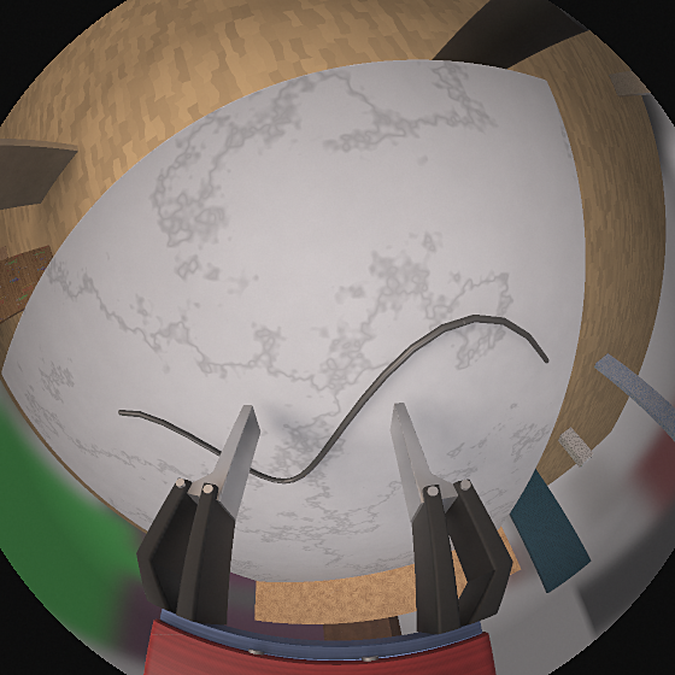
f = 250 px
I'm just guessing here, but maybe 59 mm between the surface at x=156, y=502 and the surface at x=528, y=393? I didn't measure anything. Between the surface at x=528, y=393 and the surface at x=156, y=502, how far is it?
The vector from the surface at x=156, y=502 to the surface at x=528, y=393 has a length of 453 mm.

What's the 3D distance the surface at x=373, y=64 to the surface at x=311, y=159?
Straight-line distance, the surface at x=373, y=64 to the surface at x=311, y=159: 68 mm.

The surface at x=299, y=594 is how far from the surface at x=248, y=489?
The 3D distance between the surface at x=248, y=489 and the surface at x=299, y=594 comes to 637 mm.

